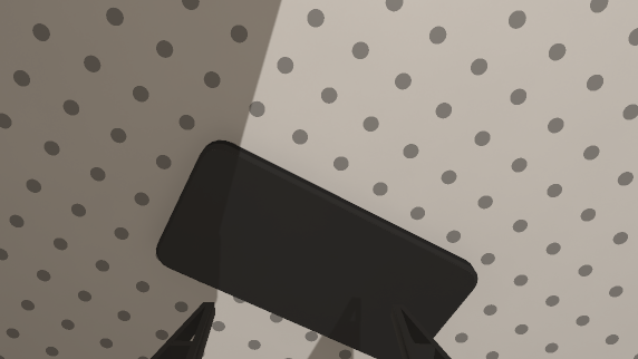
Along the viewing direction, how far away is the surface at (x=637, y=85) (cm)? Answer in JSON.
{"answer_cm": 18.5}
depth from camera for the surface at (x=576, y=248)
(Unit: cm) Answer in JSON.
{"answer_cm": 21.4}
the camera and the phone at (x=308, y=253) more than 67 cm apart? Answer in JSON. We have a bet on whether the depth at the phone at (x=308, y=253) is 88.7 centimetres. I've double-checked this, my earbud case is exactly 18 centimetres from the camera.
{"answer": false}
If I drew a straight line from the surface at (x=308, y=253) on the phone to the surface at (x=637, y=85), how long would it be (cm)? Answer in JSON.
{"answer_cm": 15.8}
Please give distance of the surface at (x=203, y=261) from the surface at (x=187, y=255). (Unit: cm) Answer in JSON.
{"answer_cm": 0.8}
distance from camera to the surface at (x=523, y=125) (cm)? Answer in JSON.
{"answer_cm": 19}
